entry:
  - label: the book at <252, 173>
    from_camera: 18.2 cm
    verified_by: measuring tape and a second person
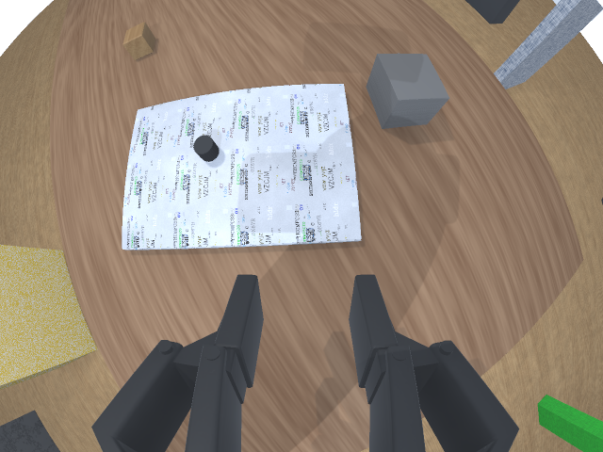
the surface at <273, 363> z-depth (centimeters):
17.6
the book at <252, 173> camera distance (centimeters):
18.2
